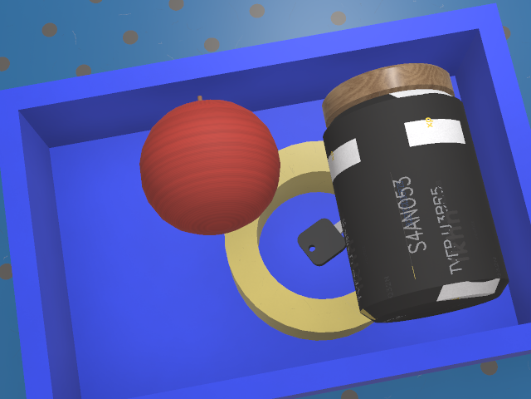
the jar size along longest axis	13.5 cm.
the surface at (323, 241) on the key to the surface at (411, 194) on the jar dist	8.9 cm.
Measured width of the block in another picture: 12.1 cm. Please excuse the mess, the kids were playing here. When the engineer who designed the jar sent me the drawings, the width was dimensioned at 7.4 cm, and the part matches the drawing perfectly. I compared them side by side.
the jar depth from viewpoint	42.9 cm.
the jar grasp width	7.4 cm.
